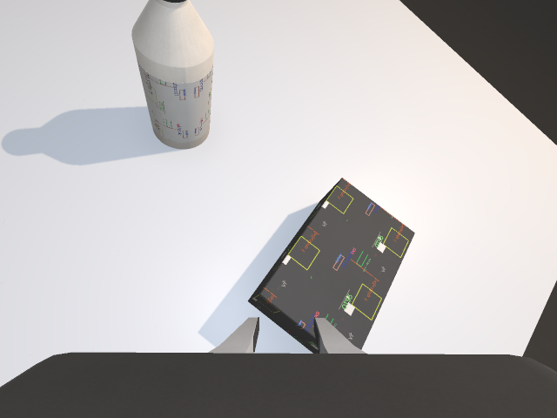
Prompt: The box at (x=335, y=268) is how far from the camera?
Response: It's roughly 26.9 centimeters from the lens.

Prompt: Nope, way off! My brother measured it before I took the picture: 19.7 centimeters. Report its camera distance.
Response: The depth is 19.7 centimeters.

